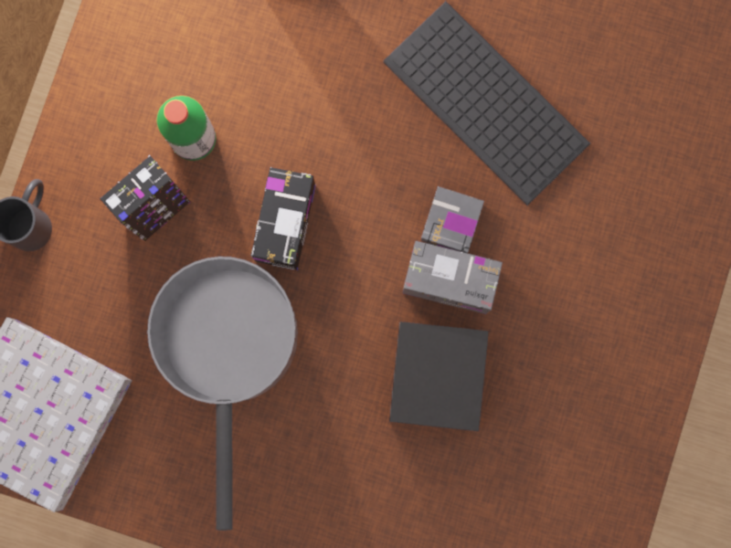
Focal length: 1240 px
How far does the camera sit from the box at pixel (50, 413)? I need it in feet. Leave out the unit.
6
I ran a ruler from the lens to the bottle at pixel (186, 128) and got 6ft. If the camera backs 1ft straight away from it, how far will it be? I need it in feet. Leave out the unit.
7
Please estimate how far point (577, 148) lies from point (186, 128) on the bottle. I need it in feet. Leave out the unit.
2
